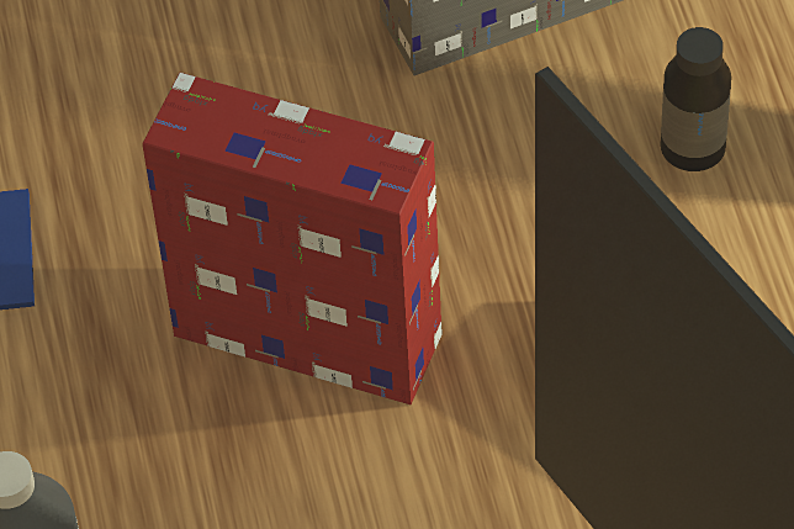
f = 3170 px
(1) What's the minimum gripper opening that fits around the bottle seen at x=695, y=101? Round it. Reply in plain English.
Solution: Maybe 4 centimeters.
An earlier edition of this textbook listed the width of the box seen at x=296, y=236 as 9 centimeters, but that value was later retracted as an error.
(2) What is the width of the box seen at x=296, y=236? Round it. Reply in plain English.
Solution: Roughly 18 centimeters.
